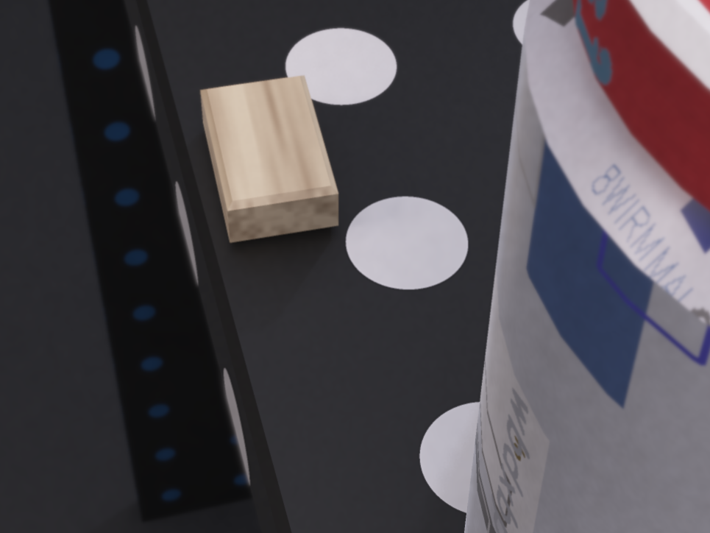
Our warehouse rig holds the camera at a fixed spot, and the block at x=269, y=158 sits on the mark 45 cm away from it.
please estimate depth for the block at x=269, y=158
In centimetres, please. The camera is 45 cm from the block at x=269, y=158.
